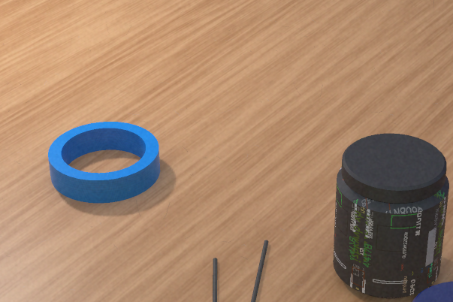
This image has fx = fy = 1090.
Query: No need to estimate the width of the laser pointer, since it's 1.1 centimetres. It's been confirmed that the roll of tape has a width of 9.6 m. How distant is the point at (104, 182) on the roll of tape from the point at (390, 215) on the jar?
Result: 27.3 centimetres
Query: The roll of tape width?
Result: Roughly 9.6 centimetres. The 9.6 m figure must have the wrong number or unit.
